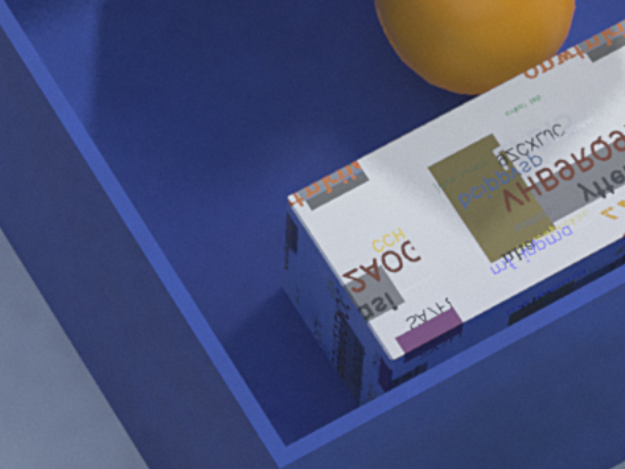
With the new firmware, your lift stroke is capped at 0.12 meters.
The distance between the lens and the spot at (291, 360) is 1.74 meters.
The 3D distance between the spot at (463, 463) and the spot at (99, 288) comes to 0.13 meters.
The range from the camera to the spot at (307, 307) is 1.74 meters.
